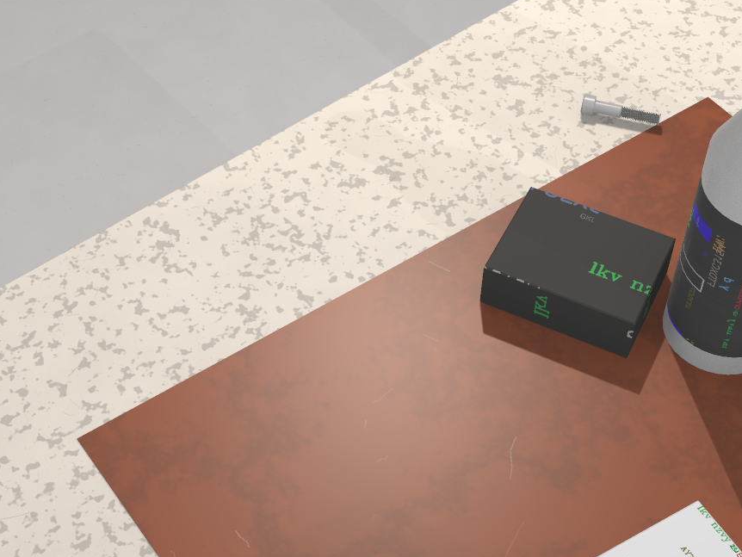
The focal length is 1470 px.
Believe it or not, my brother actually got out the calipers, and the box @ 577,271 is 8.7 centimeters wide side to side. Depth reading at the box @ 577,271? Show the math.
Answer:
Actual span ≈ 8.7 cm (from the question)
Endpoints: (500, 240), (653, 299)
Span in pixels = √((653 - 500)² + (299 - 240)²) = 164 px
Distance from the camera = focal length × actual span / span in pixels = 1470 × 8.7 / 164 = 78.0 cm
